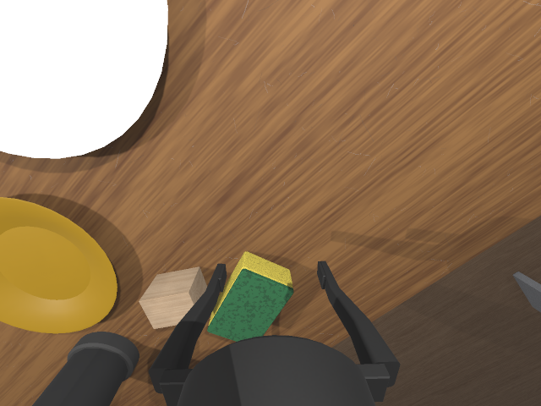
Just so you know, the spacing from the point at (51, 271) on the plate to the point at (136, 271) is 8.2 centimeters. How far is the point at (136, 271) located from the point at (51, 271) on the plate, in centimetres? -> 8.2
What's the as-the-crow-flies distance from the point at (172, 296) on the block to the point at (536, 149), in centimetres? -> 35.3
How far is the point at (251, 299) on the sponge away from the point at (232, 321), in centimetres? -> 3.4
